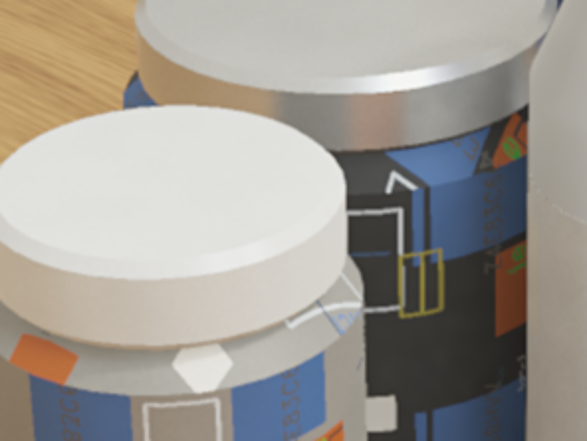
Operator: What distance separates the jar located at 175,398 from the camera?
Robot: about 41.8 cm
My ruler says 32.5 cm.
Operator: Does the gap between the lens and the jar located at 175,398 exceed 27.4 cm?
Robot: yes
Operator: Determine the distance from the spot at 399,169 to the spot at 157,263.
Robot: about 7.8 cm
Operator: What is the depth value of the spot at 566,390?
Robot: about 38.5 cm
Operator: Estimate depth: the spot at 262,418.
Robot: about 33 cm
